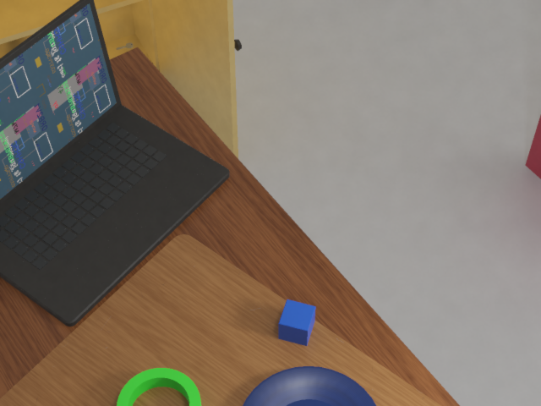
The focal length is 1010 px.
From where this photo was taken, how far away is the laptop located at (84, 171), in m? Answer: 1.49 metres or so.
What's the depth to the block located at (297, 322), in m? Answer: It's 1.3 metres away.
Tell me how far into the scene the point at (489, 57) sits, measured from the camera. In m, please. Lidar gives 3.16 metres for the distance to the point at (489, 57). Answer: The camera is 3.16 metres from the point at (489, 57).
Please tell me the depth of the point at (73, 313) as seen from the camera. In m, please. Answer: The depth is 1.45 metres.
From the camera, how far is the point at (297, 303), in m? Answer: The depth is 1.43 metres.
